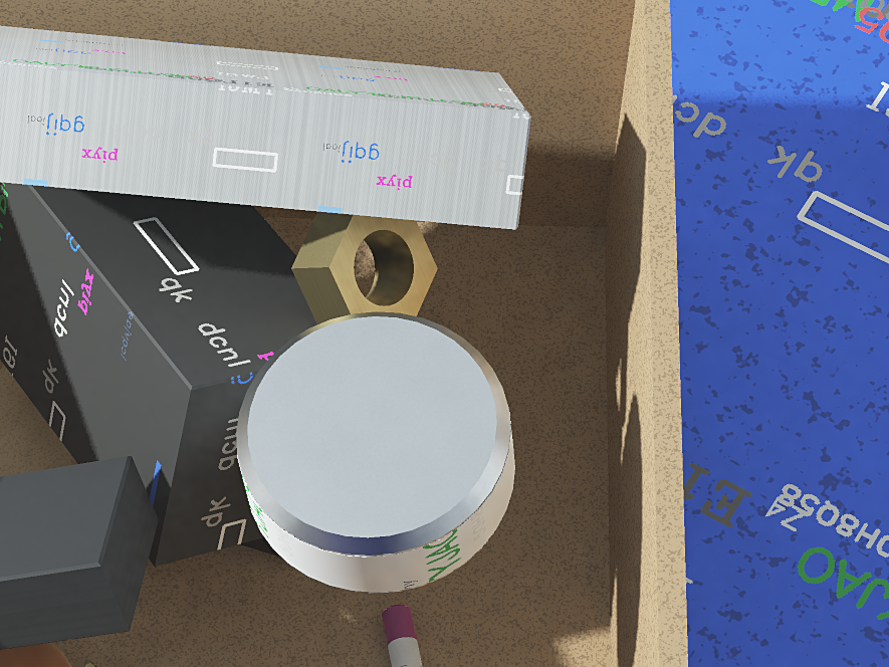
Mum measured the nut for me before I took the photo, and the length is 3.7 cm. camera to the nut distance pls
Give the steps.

Real span ≈ 3.7 cm (as stated)
Edges: (293, 265), (433, 278)
Apparent span = √((433 − 293)² + (278 − 265)²) = 141 px
Focal length ≈ 3380 px
Depth = focal length × real span / apparent span = 3380 × 3.7 / 141 = 88.7 cm
